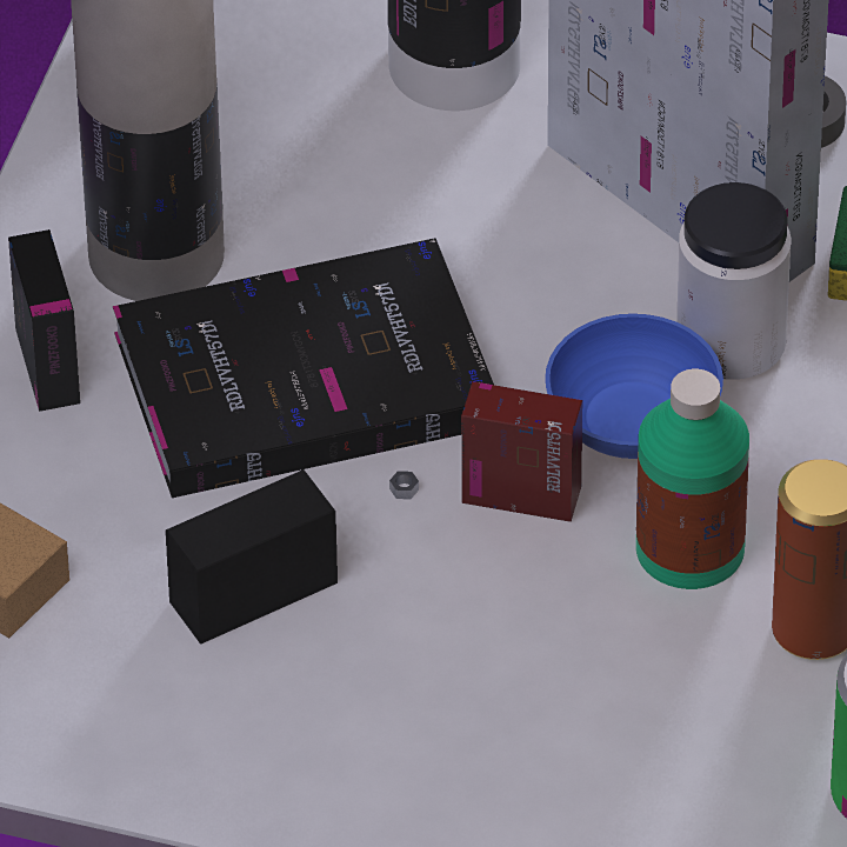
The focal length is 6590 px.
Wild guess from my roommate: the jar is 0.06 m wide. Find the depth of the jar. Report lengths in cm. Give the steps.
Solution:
Actual span ~ 7.0 cm
Edges: (677, 279), (788, 282)
Span in the image = sqrt((788 - 677)**2 + (282 - 279)**2) = 111 px
Depth = focal length * actual span / span in the image = 6590 * 7.0 / 111 = 415.6 cm
